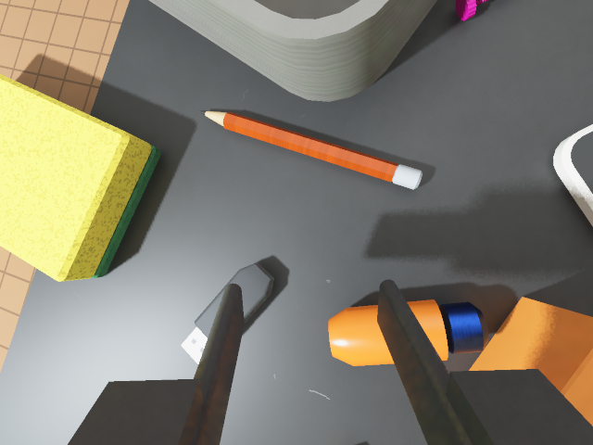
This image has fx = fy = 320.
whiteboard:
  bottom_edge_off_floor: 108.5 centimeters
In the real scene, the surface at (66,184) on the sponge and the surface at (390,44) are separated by 14 centimeters, point to point.
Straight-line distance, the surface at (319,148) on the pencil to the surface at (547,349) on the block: 9.8 centimeters.
